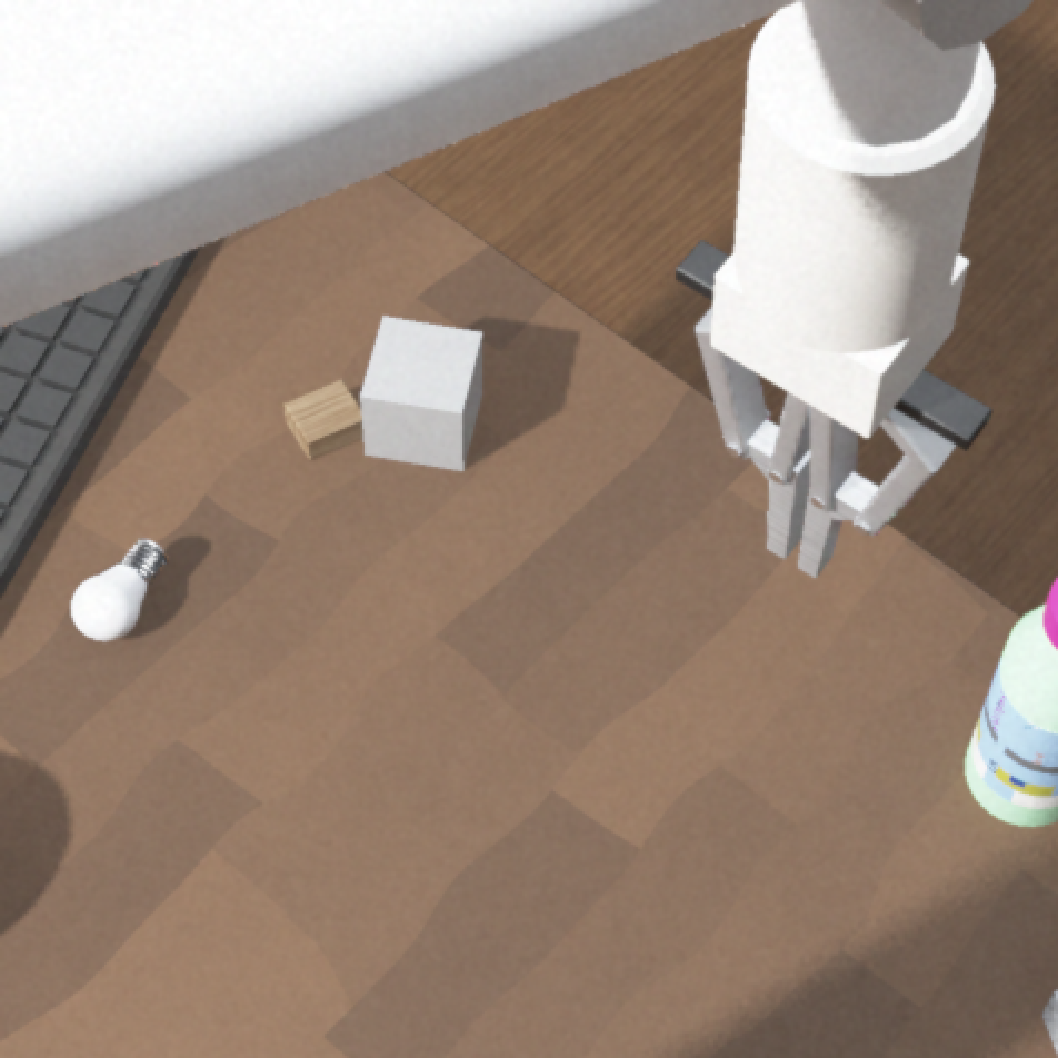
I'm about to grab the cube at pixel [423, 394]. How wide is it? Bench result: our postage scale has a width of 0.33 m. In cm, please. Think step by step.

Distance from the camera ≈ 89.5 cm
Endpoints: (365, 384), (479, 403)
Apparent size = √((479 − 365)² + (403 − 384)²) = 116 px
Focal length ≈ 2340 px
Real size = distance from the camera × apparent size ÷ focal length = 89.5 × 116 ÷ 2340 = 4.4 cm
